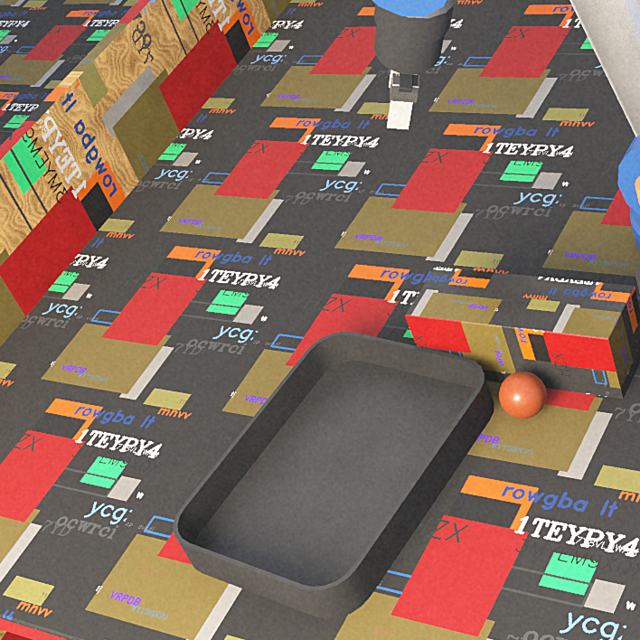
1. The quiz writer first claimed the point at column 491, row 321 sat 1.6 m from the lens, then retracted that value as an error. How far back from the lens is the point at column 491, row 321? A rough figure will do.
approx. 1.3 m
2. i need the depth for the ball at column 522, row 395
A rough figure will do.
approx. 1.3 m
